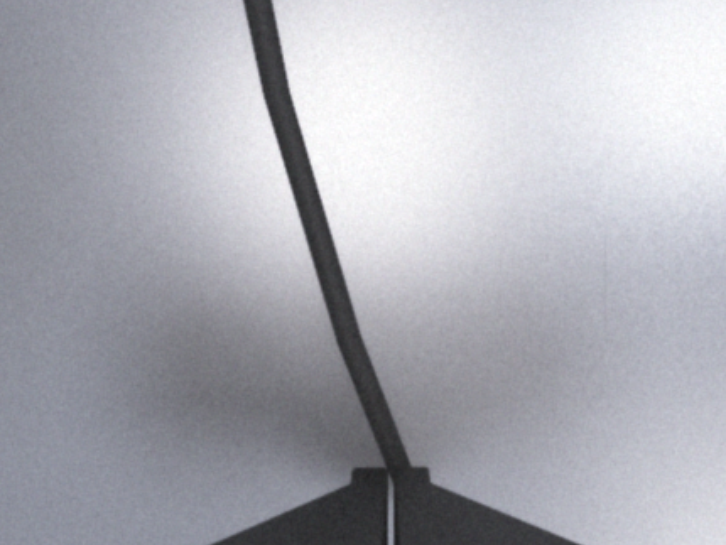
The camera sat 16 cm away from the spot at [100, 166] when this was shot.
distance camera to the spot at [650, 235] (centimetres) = 16
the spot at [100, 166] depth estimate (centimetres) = 16
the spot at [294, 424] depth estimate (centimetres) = 18
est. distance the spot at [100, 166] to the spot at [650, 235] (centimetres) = 12
